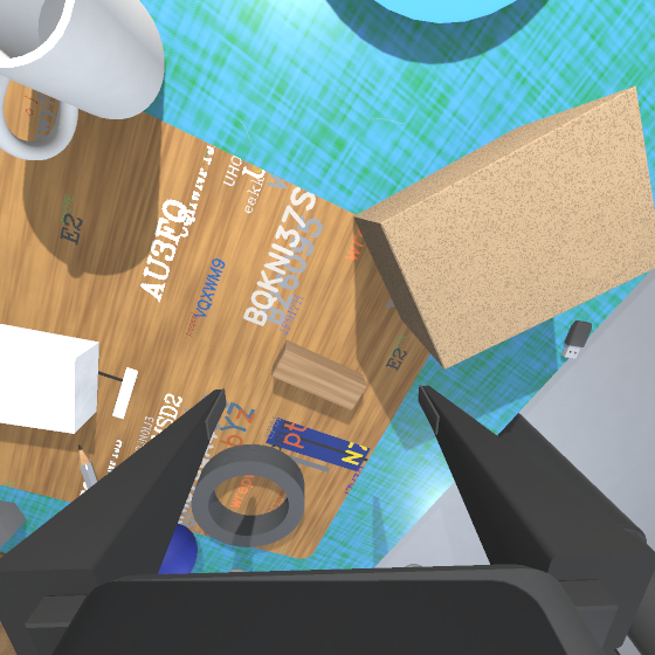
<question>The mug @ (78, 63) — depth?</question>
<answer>About 16.1 cm.</answer>
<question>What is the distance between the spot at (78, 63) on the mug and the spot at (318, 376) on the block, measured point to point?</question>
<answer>About 23.4 cm.</answer>
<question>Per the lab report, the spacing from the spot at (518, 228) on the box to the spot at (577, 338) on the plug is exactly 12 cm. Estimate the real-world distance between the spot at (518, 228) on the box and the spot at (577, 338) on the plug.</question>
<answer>12 cm.</answer>
